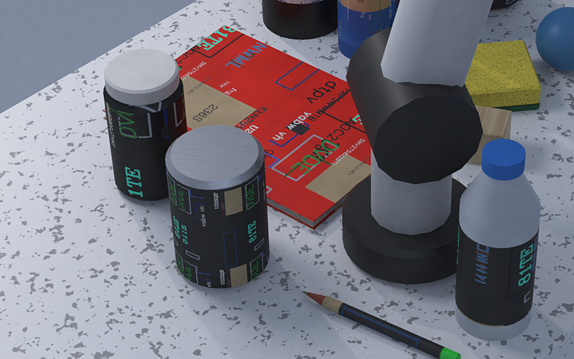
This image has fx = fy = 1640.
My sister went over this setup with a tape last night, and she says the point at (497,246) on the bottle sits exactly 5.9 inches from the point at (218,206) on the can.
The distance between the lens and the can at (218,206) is 34.4 inches.
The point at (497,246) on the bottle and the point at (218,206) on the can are 5.9 inches apart.
